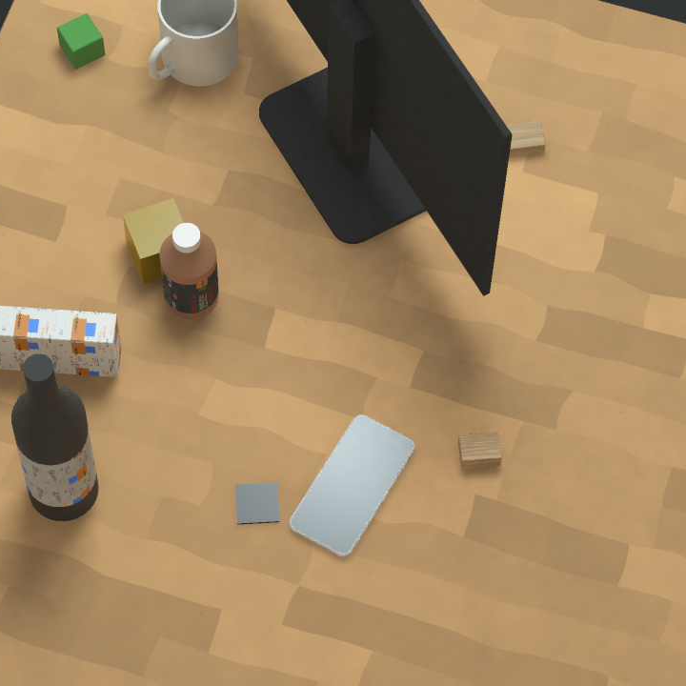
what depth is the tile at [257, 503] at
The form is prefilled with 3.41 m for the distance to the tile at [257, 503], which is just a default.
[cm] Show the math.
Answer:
True size ≈ 4.5 cm
Edges: (236, 504), (278, 502)
Size in pixels = √((278 - 236)² + (504 - 502)²) = 42 px
Focal length ≈ 2570 px
Distance = focal length × true size / size in pixels = 2570 × 4.5 / 42 = 275.4 cm
